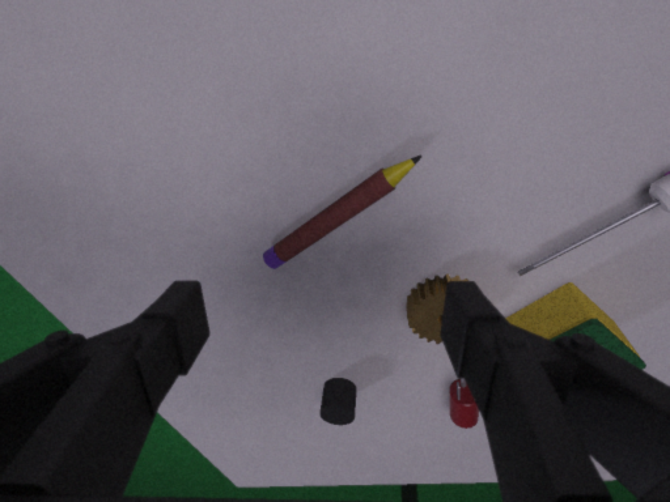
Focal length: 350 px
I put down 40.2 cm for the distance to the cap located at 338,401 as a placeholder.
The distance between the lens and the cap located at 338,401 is 31 cm.
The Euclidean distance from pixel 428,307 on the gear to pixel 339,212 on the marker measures 9.6 cm.
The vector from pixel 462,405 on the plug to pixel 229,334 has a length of 21.1 cm.
